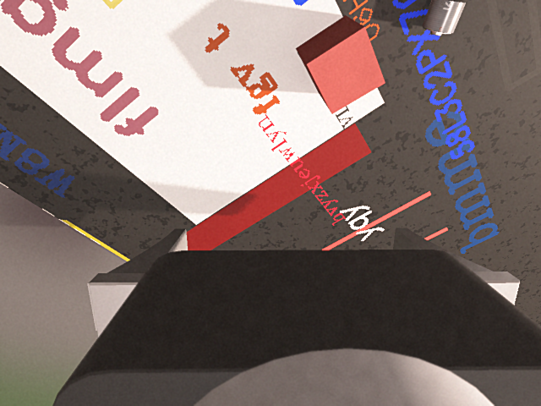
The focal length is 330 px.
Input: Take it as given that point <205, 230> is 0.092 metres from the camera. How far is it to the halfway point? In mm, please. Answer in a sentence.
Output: That would be 46 mm.
